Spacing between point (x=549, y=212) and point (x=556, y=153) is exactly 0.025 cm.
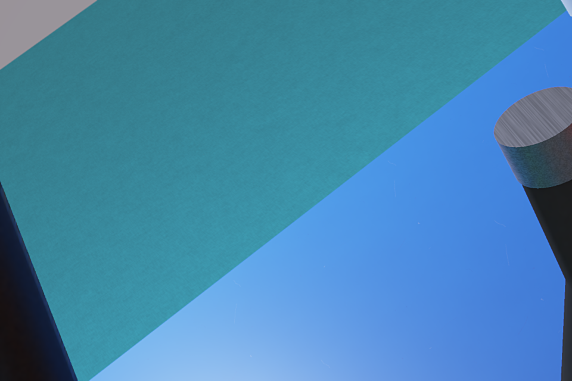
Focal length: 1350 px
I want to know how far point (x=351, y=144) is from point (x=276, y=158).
0.217 m.
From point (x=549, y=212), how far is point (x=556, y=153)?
That 0.025 cm doesn't fit this picture. I'd estimate 0.025 m.
